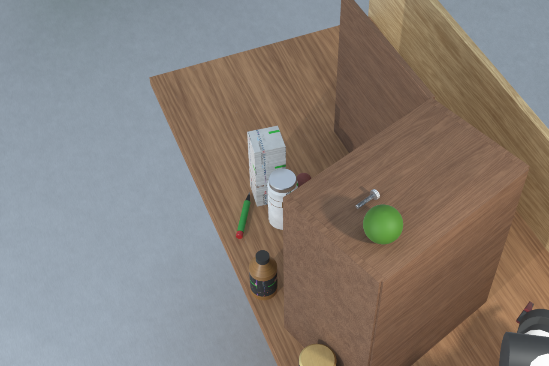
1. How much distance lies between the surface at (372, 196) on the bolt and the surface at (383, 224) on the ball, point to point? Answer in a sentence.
A string stretched from the surface at (372, 196) on the bolt to the surface at (383, 224) on the ball would measure 0.4 ft.
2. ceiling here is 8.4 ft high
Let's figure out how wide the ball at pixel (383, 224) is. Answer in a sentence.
The ball at pixel (383, 224) has a width of 0.2 ft.
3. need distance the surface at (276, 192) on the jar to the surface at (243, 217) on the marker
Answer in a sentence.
Between the surface at (276, 192) on the jar and the surface at (243, 217) on the marker, the distance is 0.5 ft.
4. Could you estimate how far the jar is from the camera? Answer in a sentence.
The camera sees the jar at a depth of 6.3 ft.
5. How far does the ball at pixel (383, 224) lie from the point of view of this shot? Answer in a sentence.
Along the camera's viewing axis, the ball at pixel (383, 224) is 4.5 ft out.
